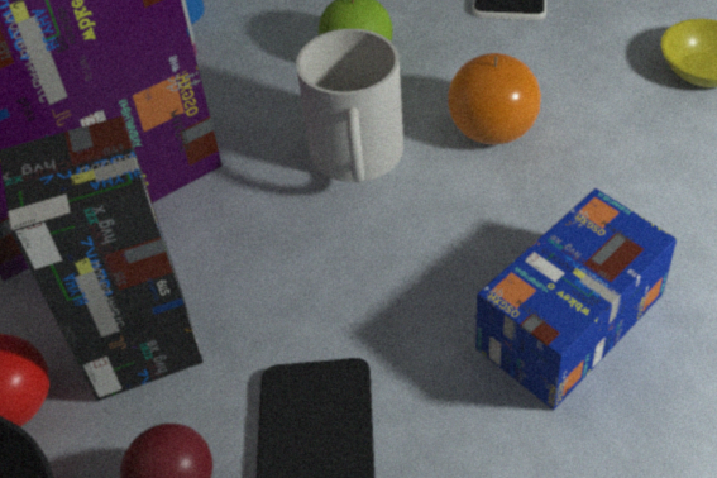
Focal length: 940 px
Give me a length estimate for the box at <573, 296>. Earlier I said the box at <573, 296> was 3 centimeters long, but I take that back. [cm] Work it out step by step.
Distance ≈ 68.3 cm
Opposite edges: (501, 367), (641, 218)
Size in the image = √((641 − 501)² + (367 − 218)²) = 204 px
True size = distance × size in the image ÷ focal length = 68.3 × 204 ÷ 940 = 14.8 cm
